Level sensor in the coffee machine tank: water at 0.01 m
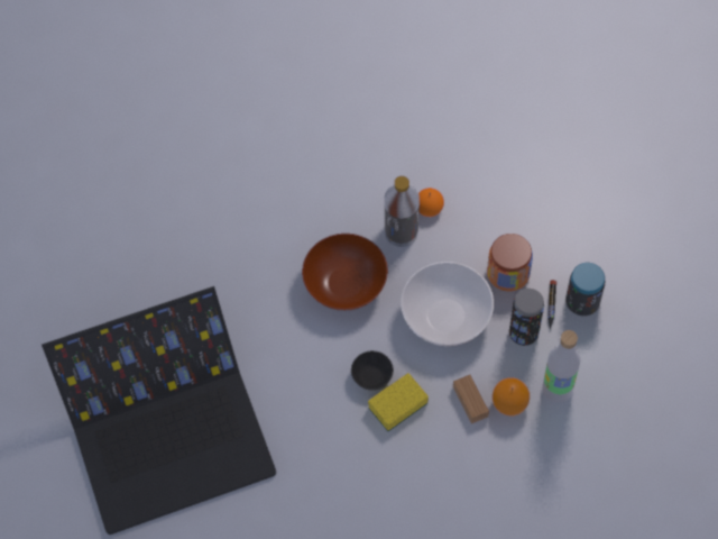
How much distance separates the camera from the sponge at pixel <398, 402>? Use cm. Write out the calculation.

Actual size ≈ 6.9 cm
Opposite edges: (388, 387), (409, 417)
Apparent size = sqrt((409 - 388)^2 + (417 - 387)^2) = 37 px
Focal length ≈ 1610 px
Depth = focal length * actual size / apparent size = 1610 * 6.9 / 37 = 300.2 cm
